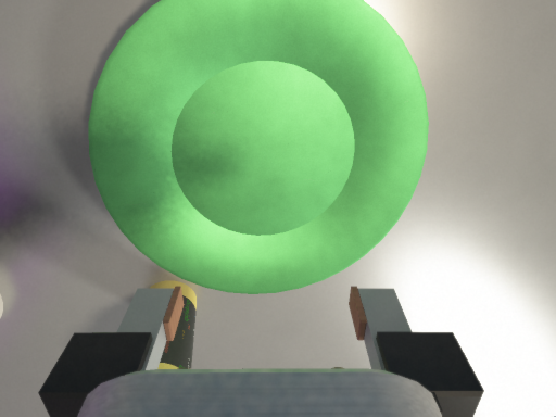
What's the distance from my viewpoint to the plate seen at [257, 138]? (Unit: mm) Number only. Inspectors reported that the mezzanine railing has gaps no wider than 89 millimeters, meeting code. 267
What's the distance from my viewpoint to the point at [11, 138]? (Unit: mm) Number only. 249
